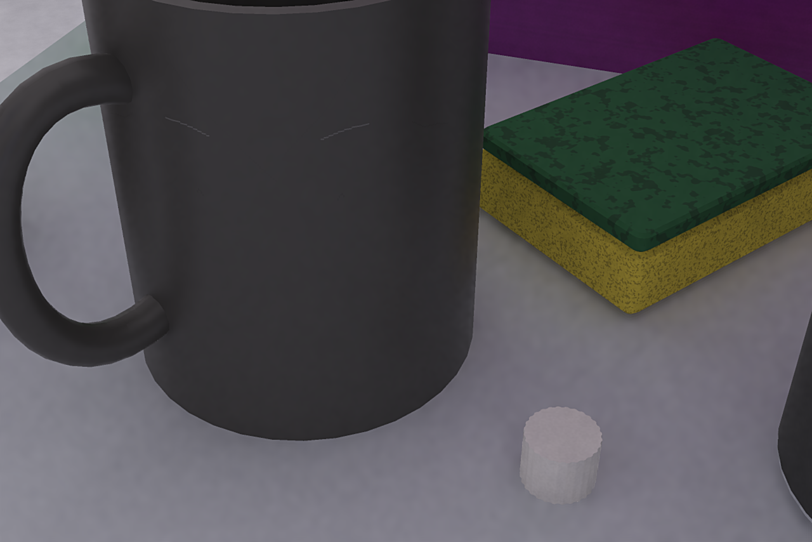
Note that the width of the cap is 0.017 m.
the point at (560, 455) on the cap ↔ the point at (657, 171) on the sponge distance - 0.099 m
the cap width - 0.017 m
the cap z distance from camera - 0.253 m
